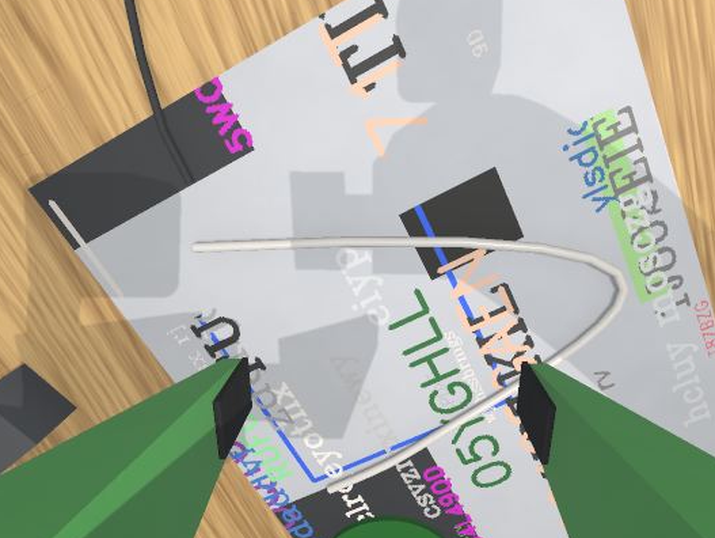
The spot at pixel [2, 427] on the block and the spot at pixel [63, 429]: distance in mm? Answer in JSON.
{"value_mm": 42}
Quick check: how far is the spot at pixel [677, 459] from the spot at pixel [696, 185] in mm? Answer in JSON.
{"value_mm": 201}
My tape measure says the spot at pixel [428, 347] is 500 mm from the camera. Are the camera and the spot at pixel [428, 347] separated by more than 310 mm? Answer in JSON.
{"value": true}
